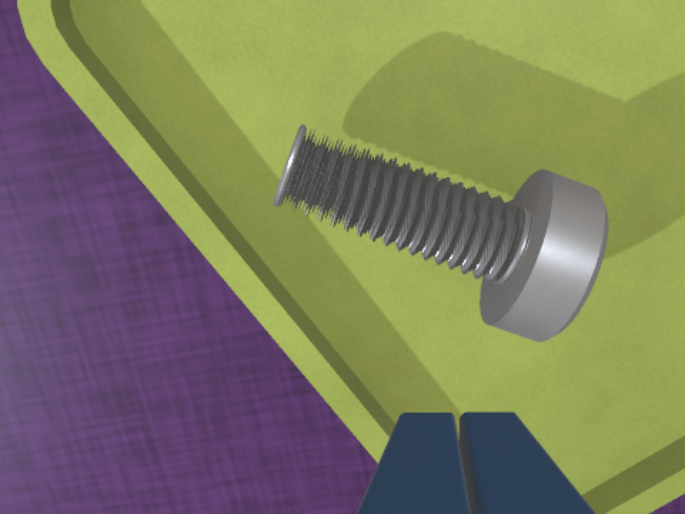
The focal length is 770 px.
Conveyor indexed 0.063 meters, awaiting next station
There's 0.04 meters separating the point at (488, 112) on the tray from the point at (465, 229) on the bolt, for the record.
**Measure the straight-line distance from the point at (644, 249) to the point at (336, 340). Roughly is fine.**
0.09 meters

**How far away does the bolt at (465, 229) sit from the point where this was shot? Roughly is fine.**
0.19 meters

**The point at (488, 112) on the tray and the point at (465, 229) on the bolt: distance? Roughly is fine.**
0.04 meters

